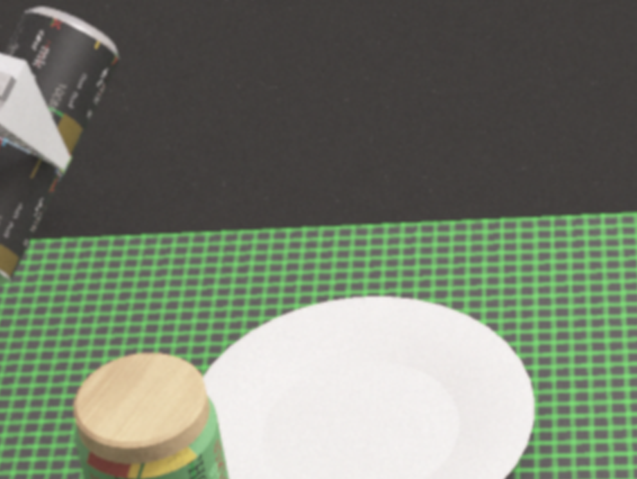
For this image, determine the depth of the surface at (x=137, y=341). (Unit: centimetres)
~137.4 centimetres
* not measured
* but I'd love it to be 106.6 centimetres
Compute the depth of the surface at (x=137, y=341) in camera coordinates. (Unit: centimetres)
~137.4 centimetres
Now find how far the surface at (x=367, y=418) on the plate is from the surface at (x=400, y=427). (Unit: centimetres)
~2 centimetres
